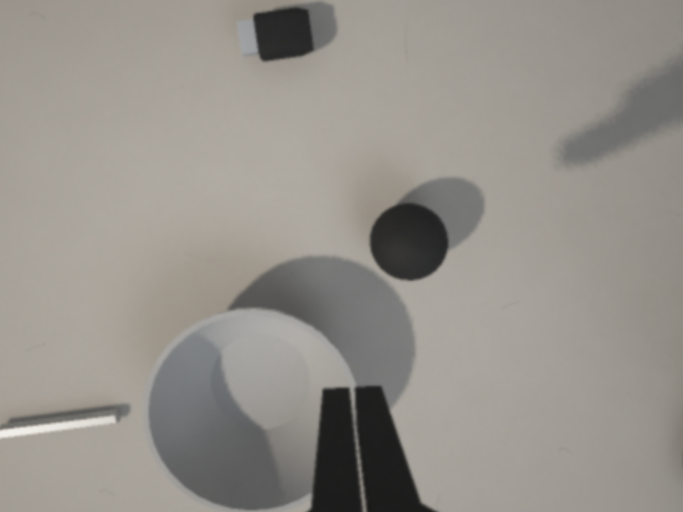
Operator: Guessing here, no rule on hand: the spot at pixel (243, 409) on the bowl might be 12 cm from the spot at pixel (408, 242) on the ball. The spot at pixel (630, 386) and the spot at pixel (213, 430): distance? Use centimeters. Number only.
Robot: 24
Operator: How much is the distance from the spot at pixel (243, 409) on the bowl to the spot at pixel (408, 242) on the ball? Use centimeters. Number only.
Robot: 13.7
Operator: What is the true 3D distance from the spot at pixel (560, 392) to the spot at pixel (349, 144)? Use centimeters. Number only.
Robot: 18.8
